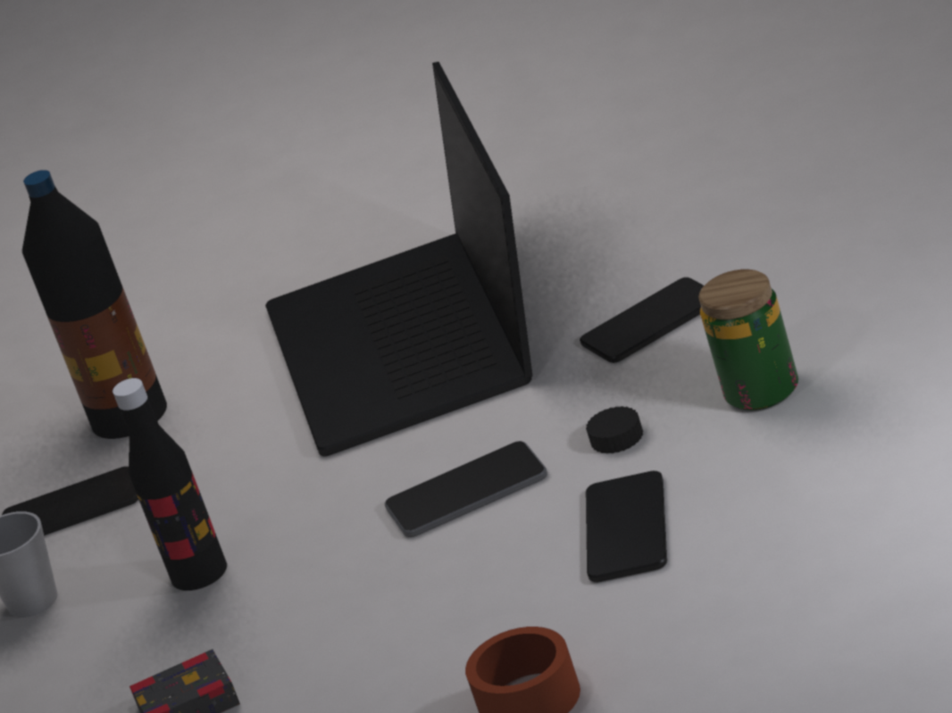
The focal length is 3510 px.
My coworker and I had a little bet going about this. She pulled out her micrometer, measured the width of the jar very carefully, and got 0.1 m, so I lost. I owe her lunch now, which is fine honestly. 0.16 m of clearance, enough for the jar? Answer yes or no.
Yes
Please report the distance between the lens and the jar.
4.52 m
